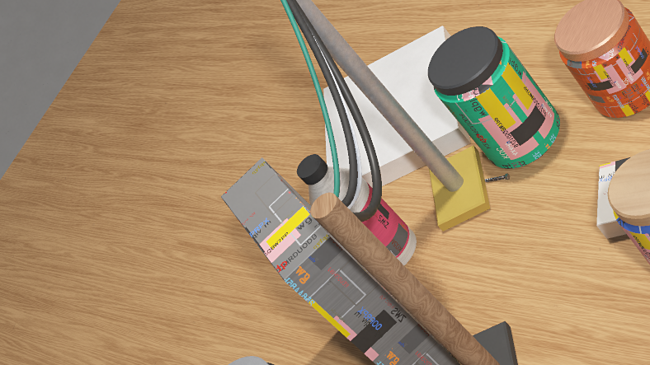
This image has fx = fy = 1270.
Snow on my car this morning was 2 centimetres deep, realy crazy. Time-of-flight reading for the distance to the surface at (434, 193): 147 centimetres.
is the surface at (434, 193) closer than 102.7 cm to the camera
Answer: no
